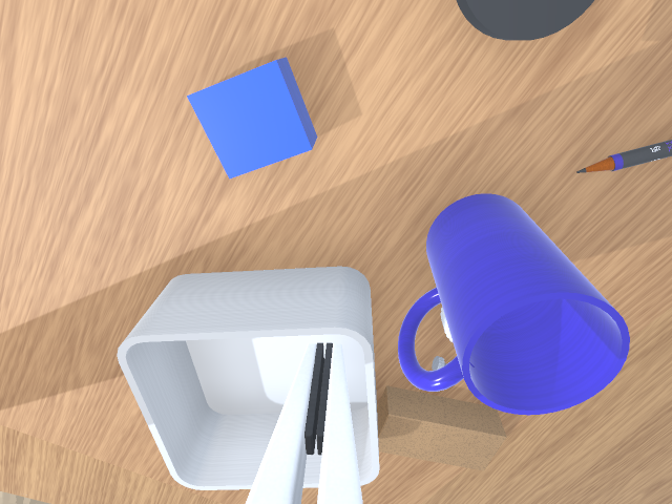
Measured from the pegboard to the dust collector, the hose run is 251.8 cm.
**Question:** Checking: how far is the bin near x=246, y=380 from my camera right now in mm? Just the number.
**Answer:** 322

